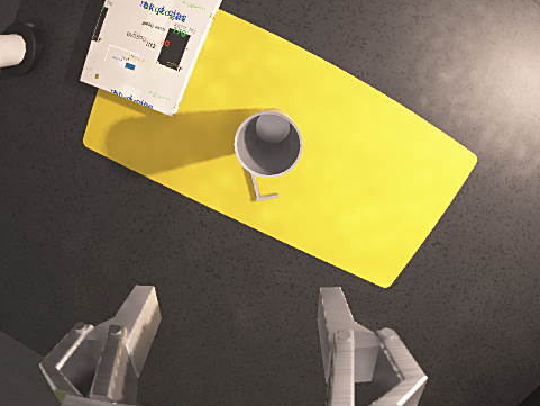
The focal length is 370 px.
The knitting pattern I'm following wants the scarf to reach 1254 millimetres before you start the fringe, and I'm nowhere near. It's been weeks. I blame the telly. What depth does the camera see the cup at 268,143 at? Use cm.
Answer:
50.6
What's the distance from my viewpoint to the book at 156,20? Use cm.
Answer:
43.2
